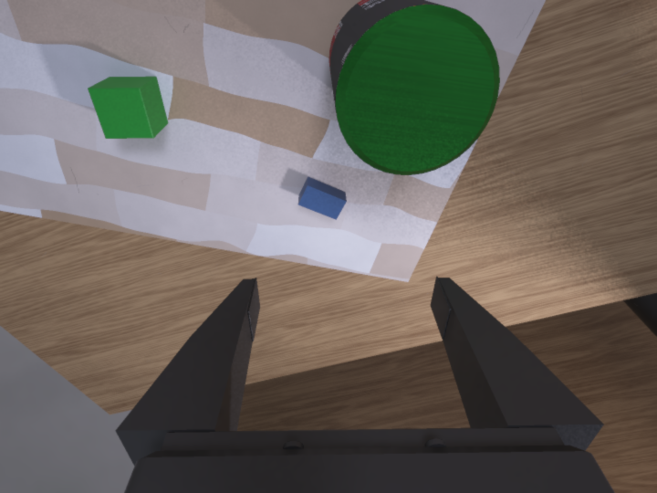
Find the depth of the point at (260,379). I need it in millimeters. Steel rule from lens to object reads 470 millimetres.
470

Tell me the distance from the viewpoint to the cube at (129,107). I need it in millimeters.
243

